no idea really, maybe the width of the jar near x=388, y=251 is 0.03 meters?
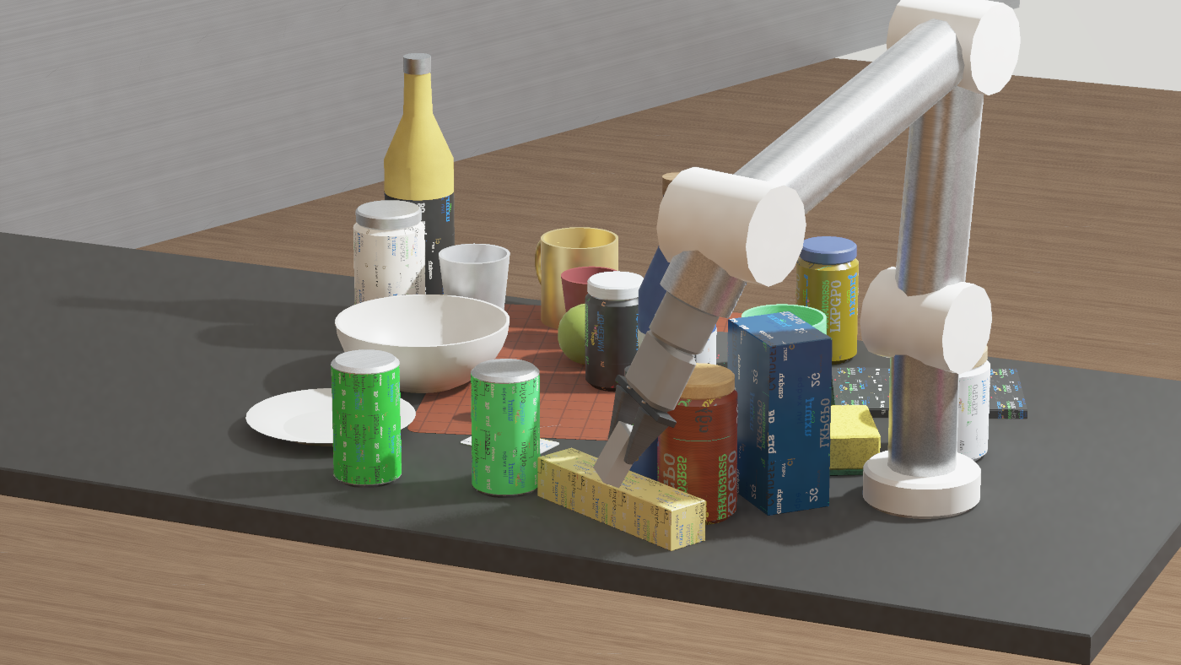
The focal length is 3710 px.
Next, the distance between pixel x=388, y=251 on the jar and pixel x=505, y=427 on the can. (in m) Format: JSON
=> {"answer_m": 0.48}
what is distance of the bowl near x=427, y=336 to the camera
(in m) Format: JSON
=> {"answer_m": 3.96}
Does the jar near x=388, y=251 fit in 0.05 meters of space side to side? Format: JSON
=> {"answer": false}
